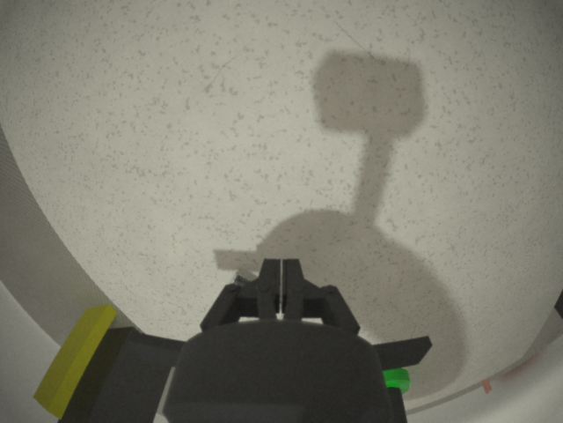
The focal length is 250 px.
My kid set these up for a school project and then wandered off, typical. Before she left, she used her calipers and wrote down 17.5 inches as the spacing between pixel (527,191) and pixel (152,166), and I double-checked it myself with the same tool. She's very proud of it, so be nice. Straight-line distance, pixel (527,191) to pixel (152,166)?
17.5 inches

